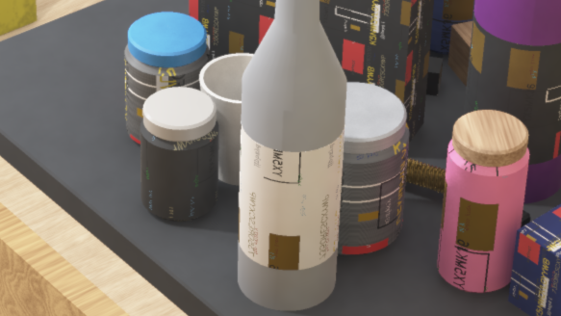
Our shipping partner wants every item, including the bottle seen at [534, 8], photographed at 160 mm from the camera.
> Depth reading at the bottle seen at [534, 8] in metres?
about 1.58 meters
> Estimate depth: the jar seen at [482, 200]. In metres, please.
about 1.54 meters
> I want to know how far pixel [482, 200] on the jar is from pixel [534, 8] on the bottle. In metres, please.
about 0.16 meters
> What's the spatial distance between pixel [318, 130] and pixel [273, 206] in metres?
about 0.07 meters
